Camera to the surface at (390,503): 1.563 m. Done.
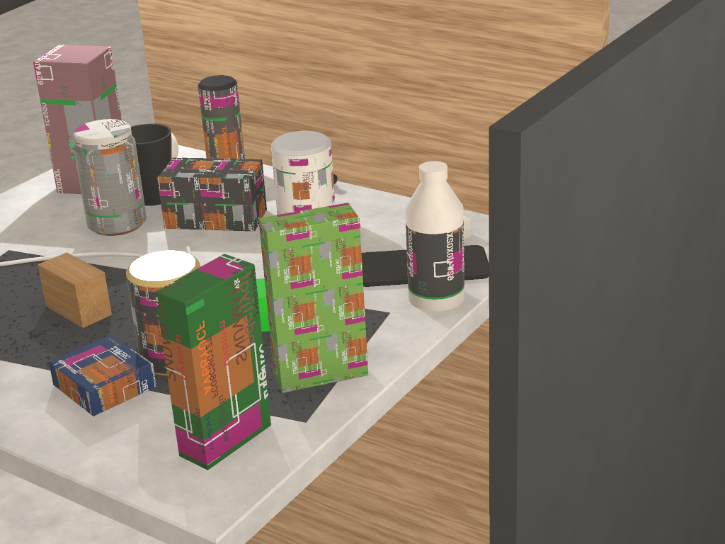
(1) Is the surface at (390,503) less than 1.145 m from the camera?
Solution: No
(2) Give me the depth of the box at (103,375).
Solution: 0.941 m
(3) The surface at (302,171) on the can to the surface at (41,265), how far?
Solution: 0.258 m
